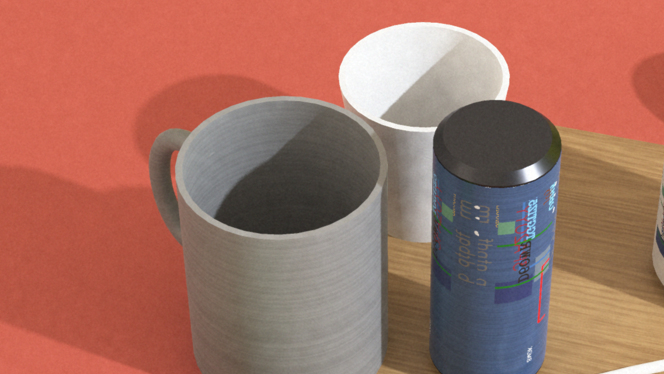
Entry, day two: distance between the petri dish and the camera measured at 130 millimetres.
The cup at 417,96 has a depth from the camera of 962 millimetres.
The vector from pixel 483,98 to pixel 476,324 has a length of 141 millimetres.
